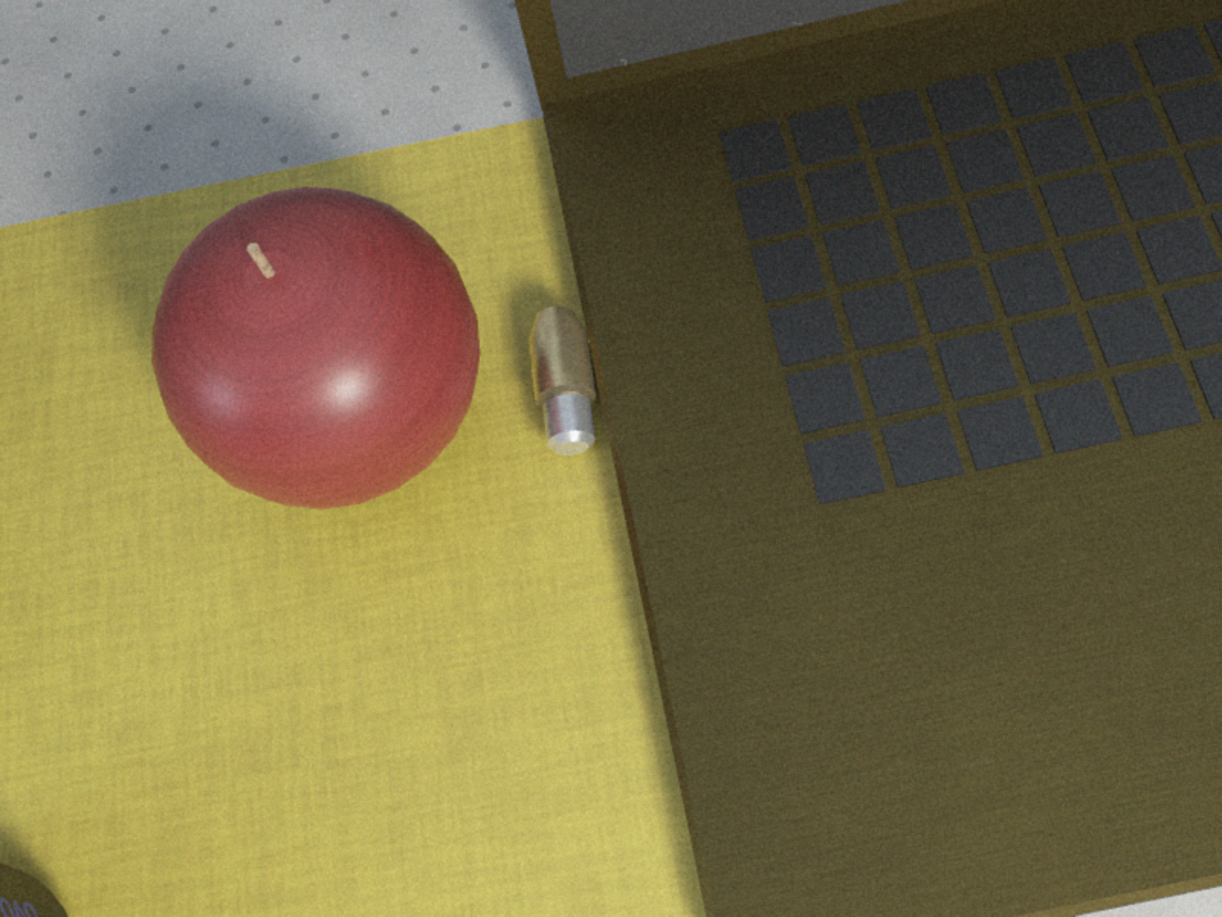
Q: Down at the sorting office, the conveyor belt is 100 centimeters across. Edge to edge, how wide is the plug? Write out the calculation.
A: Distance from the camera ≈ 34.4 cm
Edges: (533, 384), (592, 377)
Size in pixels = √((592 - 533)² + (384 - 377)²) = 59 px
Focal length ≈ 1360 px
Real size = distance from the camera · size in pixels / focal length = 34.4 · 59 / 1360 = 1.5 cm
